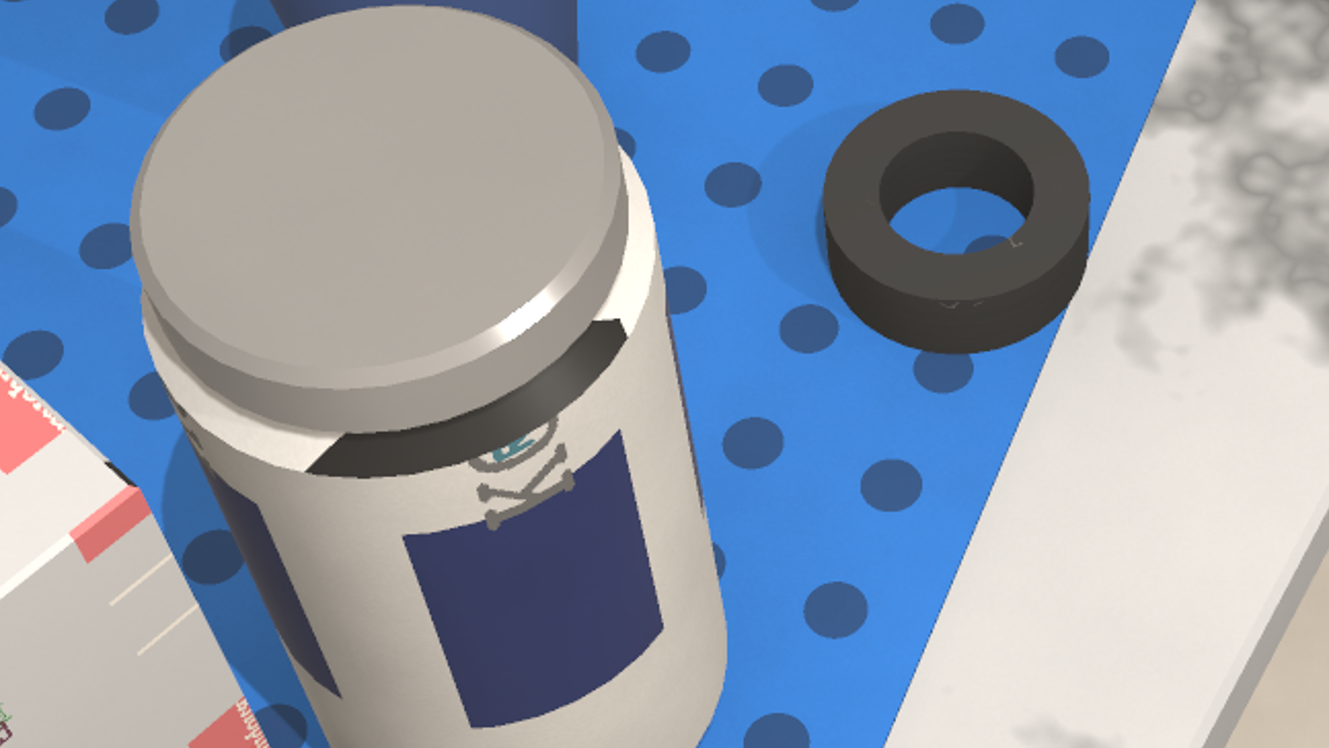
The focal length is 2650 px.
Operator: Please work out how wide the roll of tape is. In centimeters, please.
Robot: 5.3 cm.
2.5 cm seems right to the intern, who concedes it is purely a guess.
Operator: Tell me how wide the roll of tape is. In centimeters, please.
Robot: 5.3 cm.
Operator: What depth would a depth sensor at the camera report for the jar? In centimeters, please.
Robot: 36.8 cm.
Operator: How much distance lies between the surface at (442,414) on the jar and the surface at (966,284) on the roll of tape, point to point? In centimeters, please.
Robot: 17.7 cm.
